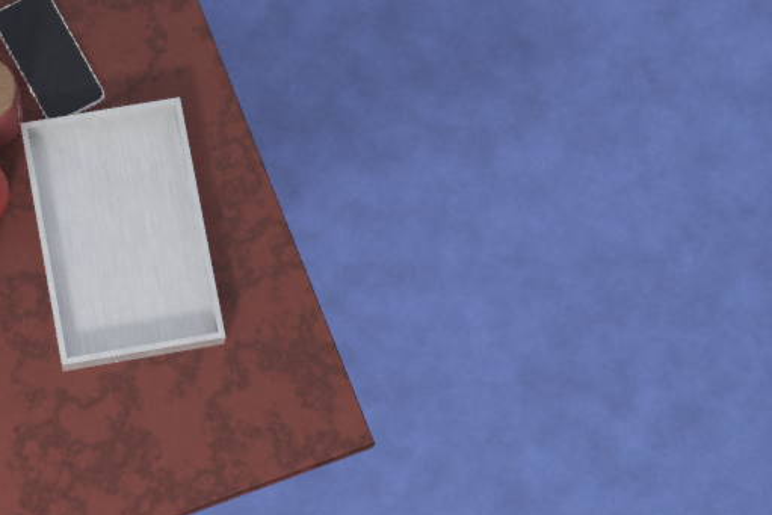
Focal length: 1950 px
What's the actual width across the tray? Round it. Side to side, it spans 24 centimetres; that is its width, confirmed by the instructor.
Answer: 24 centimetres
